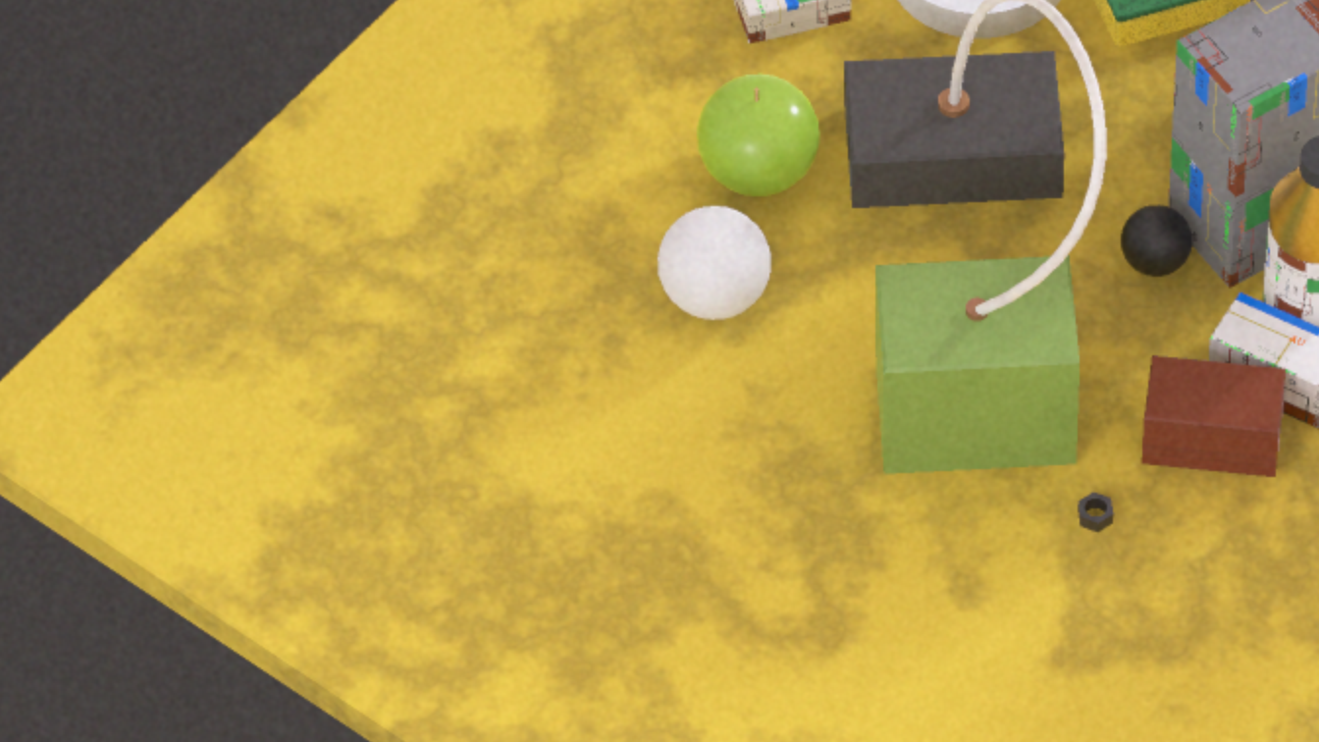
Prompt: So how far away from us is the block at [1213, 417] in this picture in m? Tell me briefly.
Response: It's about 3.93 metres away.

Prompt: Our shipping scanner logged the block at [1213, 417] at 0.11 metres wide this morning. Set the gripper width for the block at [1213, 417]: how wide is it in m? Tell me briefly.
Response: The answer is 0.11 metres.

